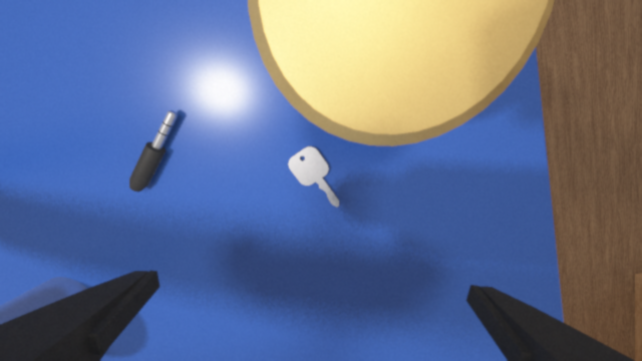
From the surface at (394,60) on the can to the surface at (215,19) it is 14.8 cm.
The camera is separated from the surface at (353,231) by 20.4 cm.
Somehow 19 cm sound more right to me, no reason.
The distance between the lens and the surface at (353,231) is 20.4 cm.
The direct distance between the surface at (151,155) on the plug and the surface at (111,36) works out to 8 cm.
